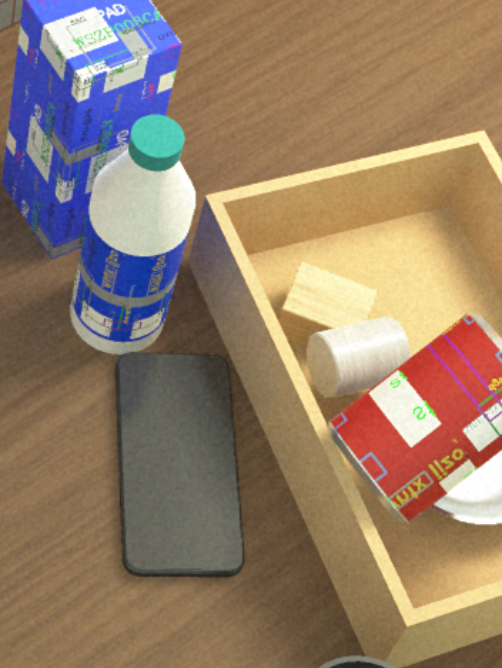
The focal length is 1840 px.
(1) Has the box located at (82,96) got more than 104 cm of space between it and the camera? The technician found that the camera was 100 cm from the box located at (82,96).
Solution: Nope.
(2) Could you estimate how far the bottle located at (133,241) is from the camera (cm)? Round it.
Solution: Approx. 101 cm.
